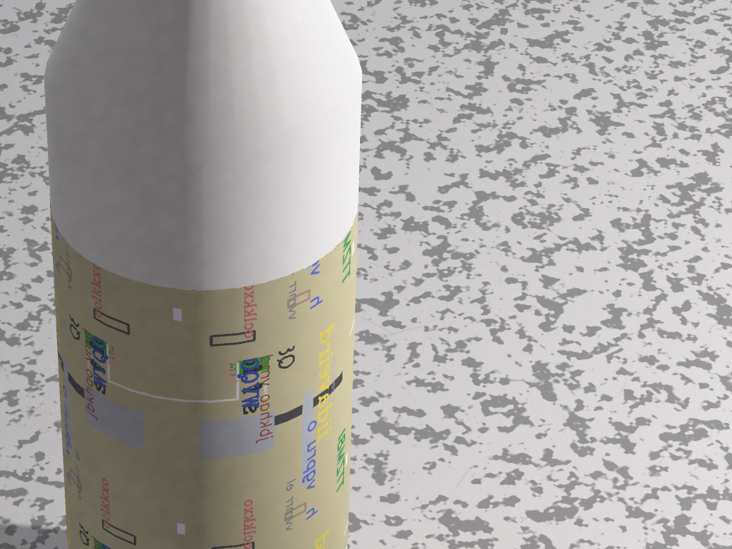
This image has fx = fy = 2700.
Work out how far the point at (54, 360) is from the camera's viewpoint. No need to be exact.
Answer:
around 34 inches
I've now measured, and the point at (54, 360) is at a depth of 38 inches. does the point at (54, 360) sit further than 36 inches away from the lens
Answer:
yes
